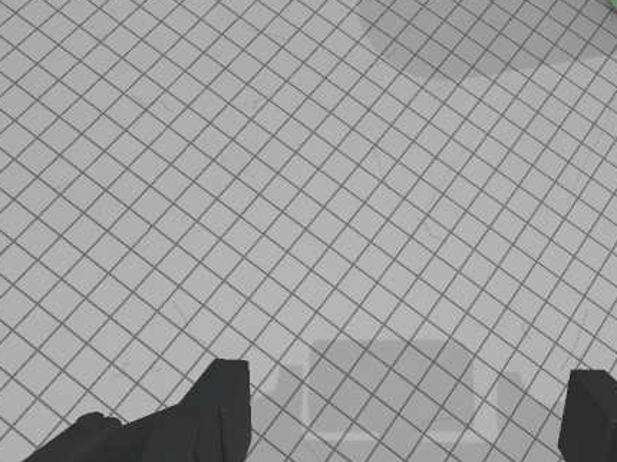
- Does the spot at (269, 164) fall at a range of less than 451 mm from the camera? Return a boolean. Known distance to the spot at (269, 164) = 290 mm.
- True
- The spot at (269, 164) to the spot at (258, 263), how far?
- 59 mm
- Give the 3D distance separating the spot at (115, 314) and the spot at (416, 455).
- 172 mm
